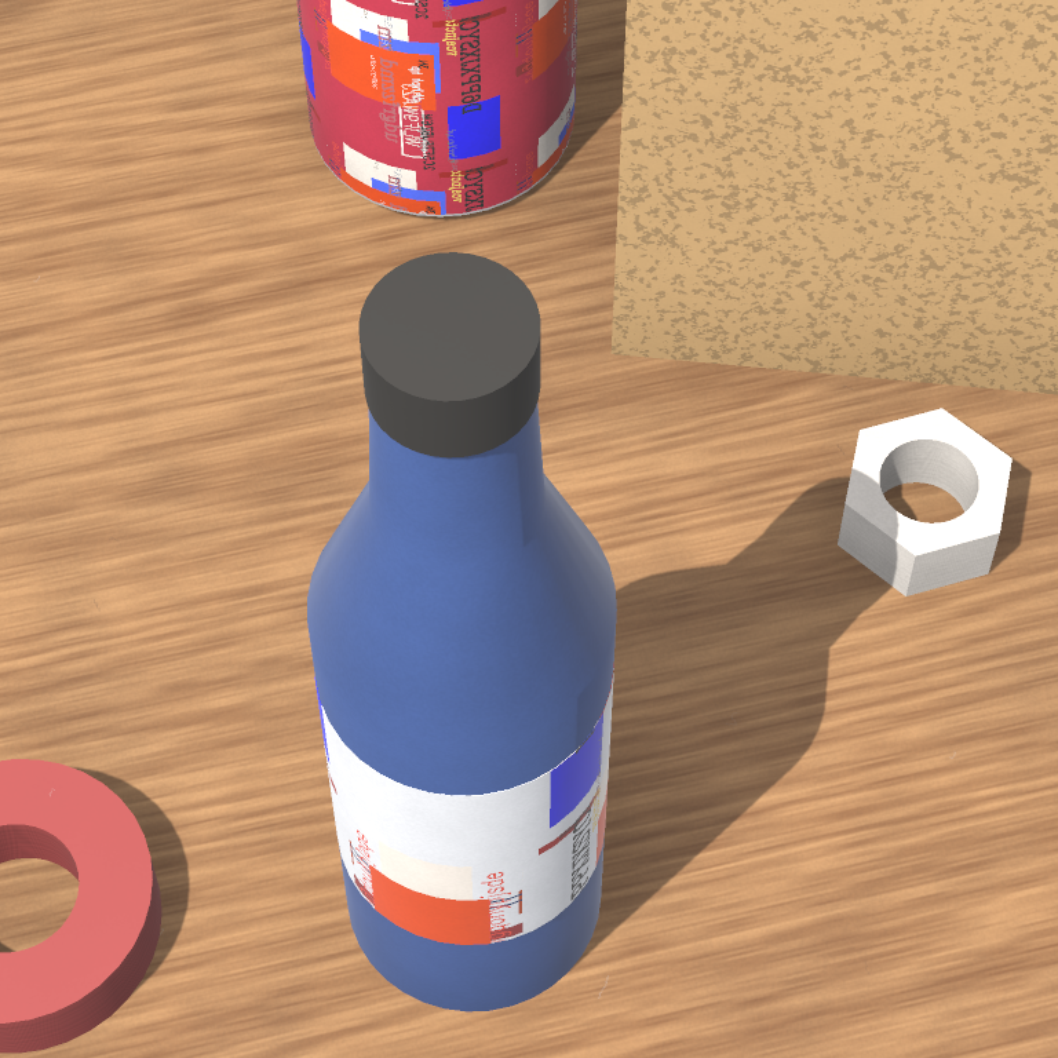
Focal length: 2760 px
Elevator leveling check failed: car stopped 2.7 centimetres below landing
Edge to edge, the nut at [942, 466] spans 3.8 centimetres.
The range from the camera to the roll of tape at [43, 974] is 62.2 centimetres.
